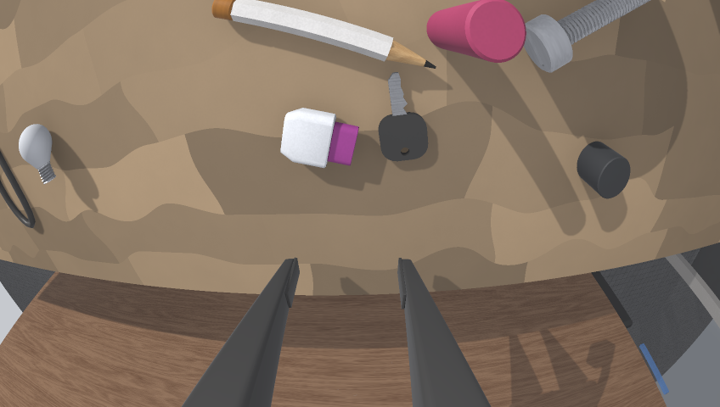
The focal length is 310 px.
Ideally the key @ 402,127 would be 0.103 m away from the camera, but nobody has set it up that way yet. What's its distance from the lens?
0.13 m
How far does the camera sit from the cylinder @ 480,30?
0.064 m
